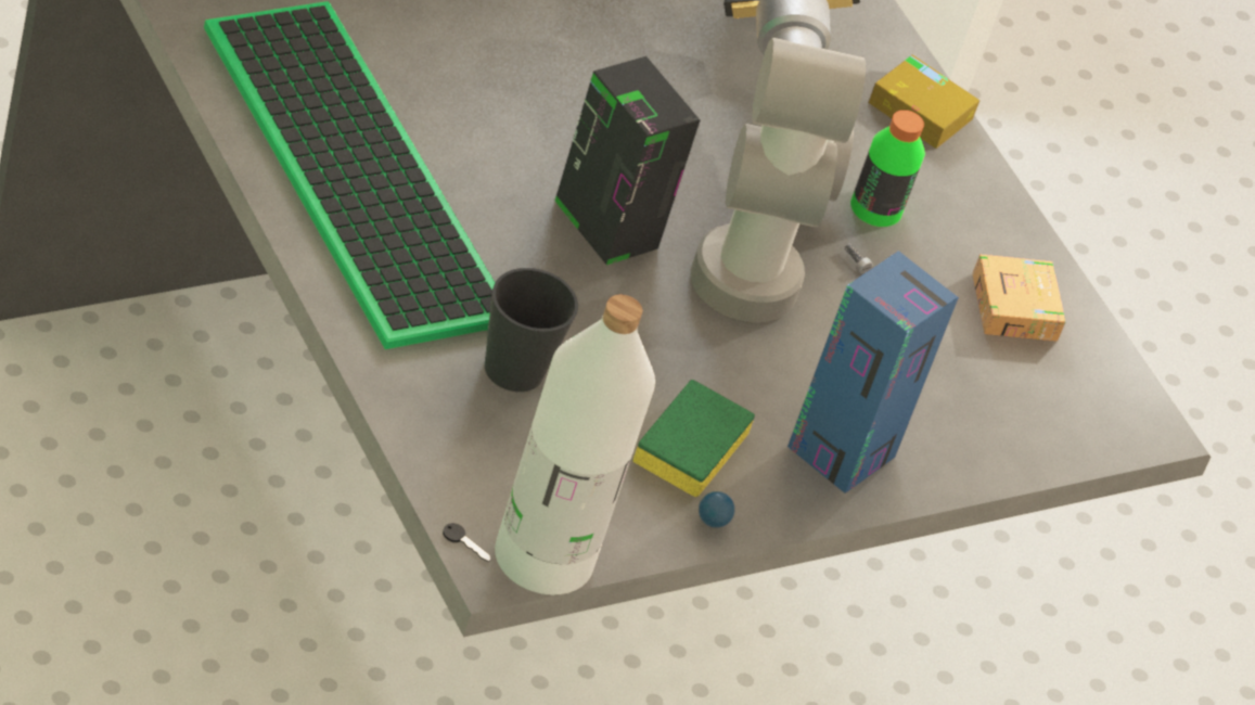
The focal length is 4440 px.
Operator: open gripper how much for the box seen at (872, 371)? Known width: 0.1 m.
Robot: 0.1 m.
